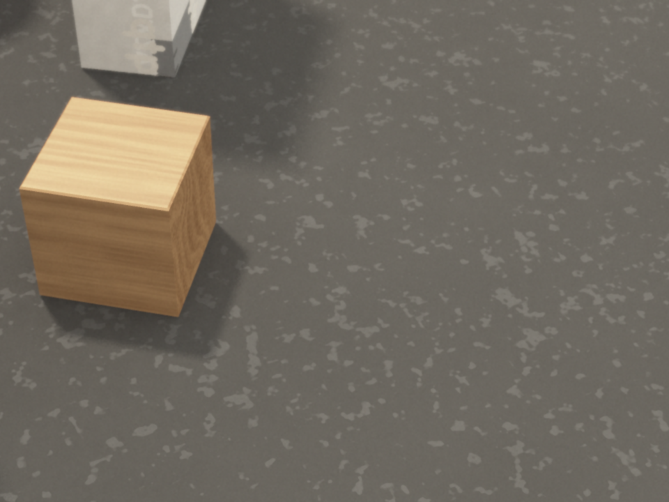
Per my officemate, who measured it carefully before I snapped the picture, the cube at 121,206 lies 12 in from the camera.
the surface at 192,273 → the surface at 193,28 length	4 in
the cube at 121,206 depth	12 in
